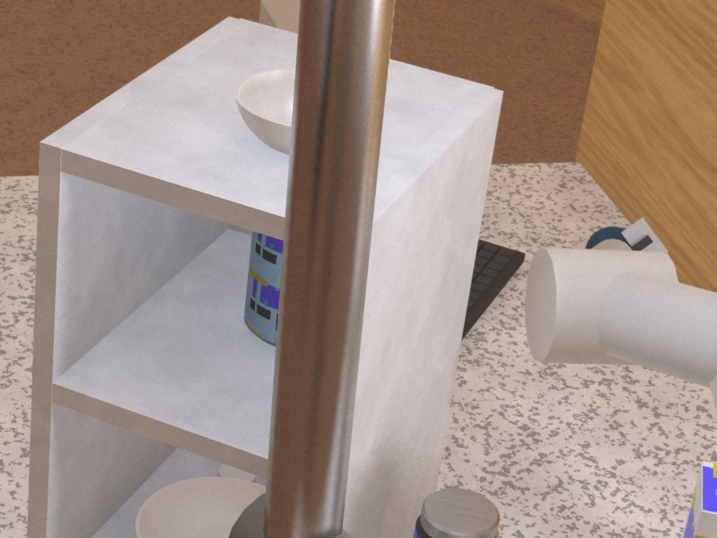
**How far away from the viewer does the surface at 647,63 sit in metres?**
2.13m.

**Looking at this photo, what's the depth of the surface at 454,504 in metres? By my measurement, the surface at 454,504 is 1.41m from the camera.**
1.41m.

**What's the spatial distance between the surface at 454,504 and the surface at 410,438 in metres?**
0.1m.

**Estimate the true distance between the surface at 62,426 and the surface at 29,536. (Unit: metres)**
0.11m.

